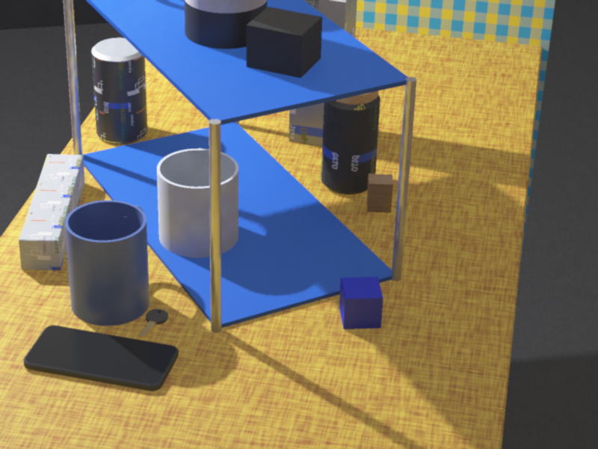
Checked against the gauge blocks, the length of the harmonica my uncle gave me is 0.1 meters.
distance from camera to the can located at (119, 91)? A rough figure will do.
around 1.7 meters
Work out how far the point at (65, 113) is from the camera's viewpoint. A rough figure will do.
around 3.5 meters
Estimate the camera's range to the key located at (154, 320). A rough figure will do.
around 1.4 meters
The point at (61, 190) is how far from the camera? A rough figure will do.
around 1.6 meters
